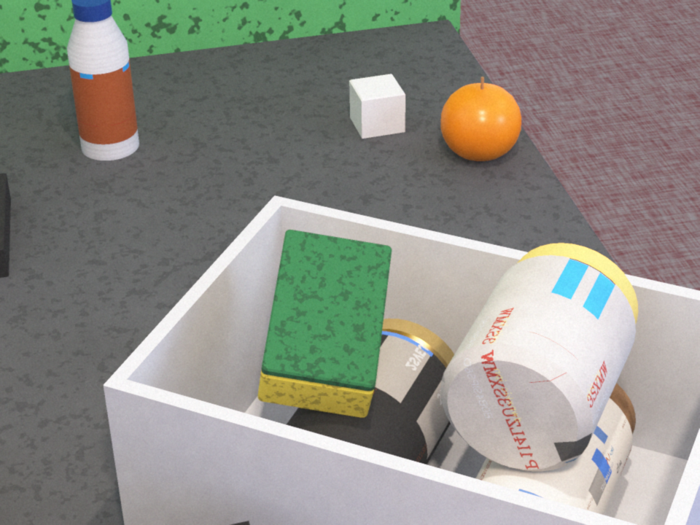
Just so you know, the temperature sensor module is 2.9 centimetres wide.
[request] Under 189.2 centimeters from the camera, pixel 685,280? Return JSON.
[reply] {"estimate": false}
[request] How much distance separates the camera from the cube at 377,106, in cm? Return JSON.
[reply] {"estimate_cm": 117.7}
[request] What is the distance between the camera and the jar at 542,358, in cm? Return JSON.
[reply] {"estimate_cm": 70.7}
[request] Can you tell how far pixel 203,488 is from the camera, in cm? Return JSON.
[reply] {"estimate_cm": 75.7}
